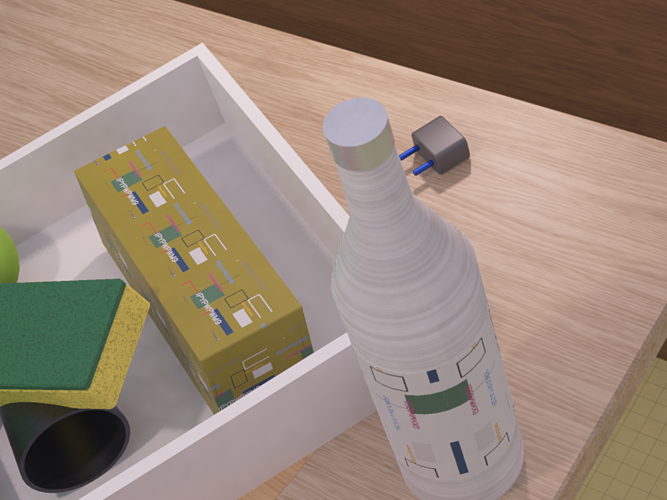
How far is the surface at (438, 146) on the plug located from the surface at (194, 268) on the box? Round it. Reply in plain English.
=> Measured in 3D, the distance from the surface at (438, 146) on the plug to the surface at (194, 268) on the box is 0.21 m.
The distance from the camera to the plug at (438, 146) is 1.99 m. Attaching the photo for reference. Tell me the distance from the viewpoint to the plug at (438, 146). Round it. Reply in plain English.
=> The depth of the plug at (438, 146) is 1.99 m.
